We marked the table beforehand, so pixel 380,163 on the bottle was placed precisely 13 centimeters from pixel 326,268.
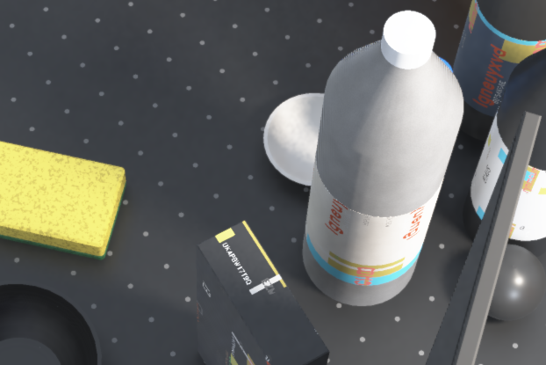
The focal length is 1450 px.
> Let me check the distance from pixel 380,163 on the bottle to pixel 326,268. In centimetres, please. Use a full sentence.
As the crow flies, pixel 380,163 on the bottle to pixel 326,268 is 13 centimeters.
